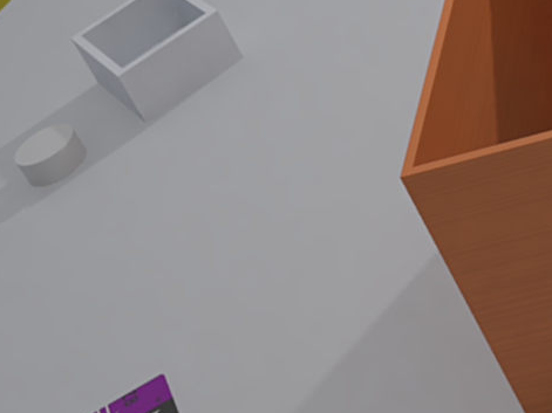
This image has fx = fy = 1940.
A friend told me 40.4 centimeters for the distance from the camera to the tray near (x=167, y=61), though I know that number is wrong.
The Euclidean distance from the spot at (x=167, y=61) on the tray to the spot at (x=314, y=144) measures 18.2 centimeters.
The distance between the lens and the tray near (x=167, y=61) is 147.7 centimeters.
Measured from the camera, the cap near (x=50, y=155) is 146.7 centimeters away.
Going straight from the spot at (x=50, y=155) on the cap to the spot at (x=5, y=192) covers 5.8 centimeters.
